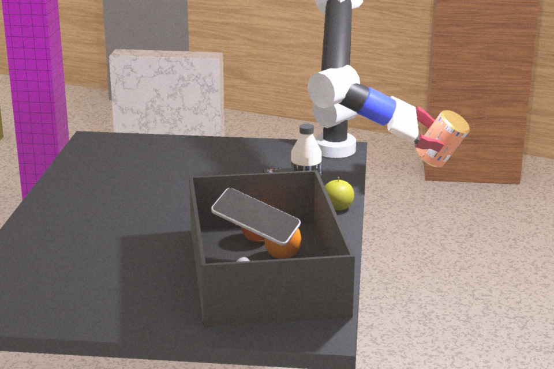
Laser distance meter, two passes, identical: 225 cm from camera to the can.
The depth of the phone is 197 cm.
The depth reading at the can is 225 cm.
